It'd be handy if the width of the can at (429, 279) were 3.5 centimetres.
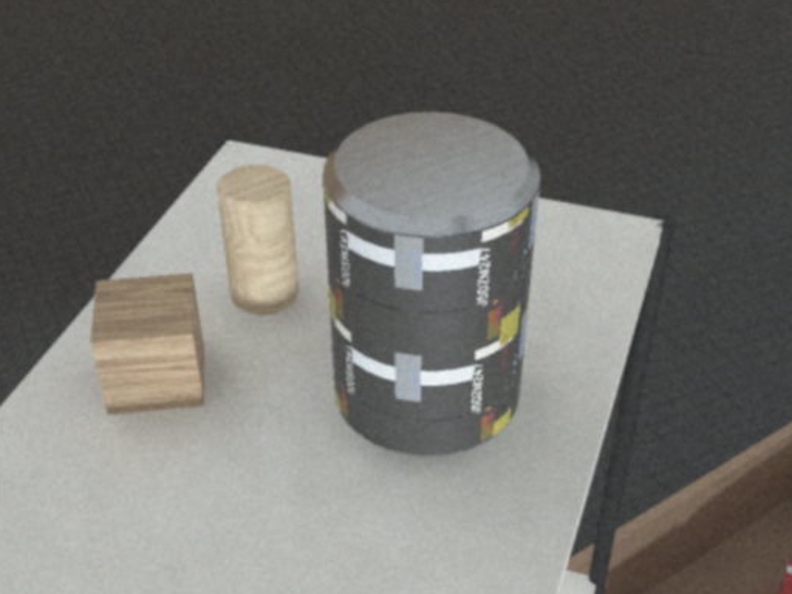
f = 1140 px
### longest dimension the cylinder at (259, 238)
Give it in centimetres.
Estimated 6.3 centimetres.

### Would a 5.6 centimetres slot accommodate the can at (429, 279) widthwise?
No

